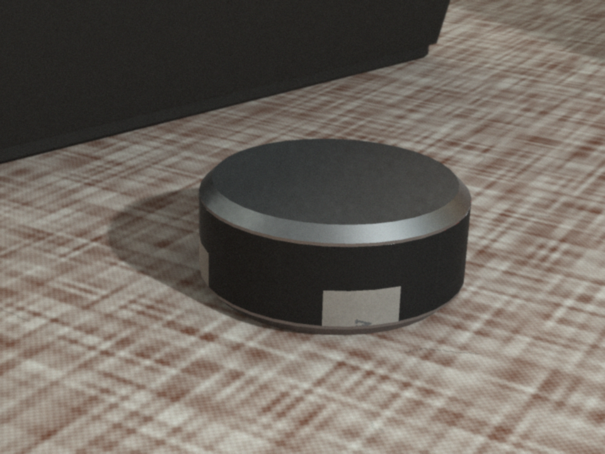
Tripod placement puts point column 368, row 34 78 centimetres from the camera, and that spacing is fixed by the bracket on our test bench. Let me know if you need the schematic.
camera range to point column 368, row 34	78 centimetres
